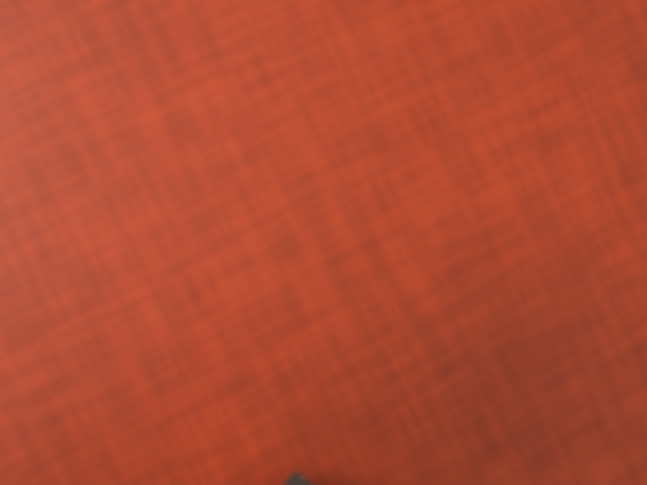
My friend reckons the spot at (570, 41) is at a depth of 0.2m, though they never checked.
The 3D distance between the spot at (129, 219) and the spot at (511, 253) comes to 0.08m.
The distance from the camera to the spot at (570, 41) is 0.19m.
